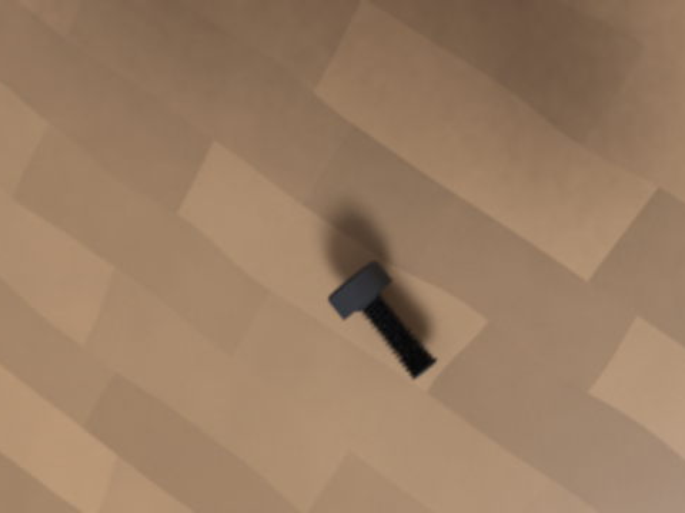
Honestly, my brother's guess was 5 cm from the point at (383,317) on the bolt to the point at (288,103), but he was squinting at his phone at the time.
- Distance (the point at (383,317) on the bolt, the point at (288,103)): 6 cm
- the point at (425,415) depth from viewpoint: 22 cm
